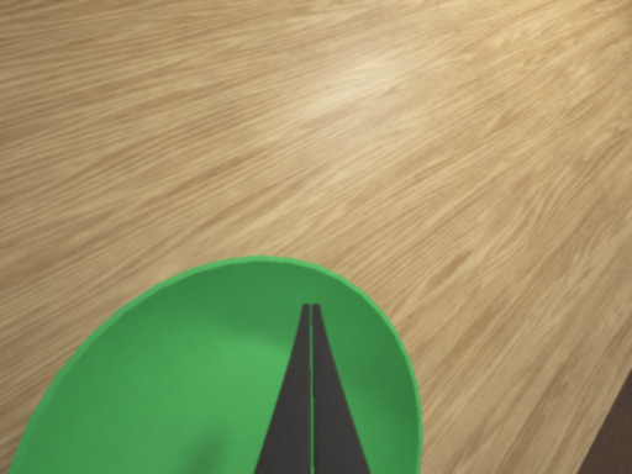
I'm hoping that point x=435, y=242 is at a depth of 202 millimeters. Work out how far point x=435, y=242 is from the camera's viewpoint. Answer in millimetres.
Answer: 238
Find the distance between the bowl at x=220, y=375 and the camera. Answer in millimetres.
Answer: 163
